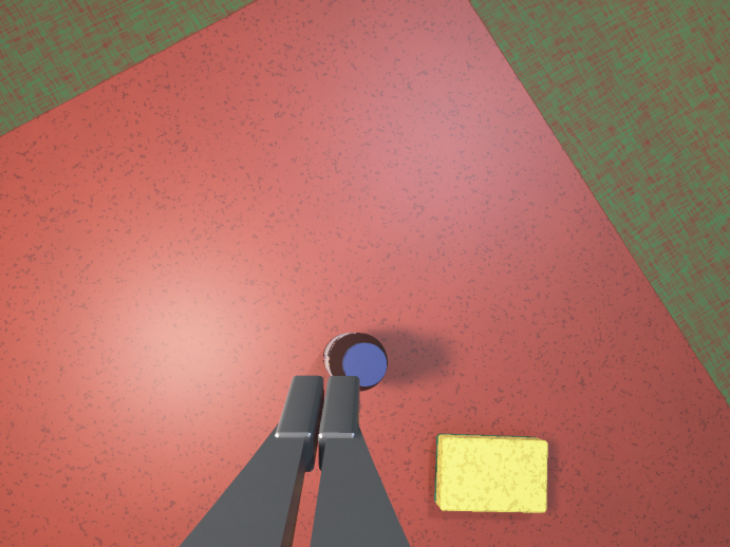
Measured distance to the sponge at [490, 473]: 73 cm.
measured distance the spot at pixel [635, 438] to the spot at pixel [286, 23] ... 70.2 cm.
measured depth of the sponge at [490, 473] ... 73 cm.
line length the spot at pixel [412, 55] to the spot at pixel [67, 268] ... 51.1 cm.
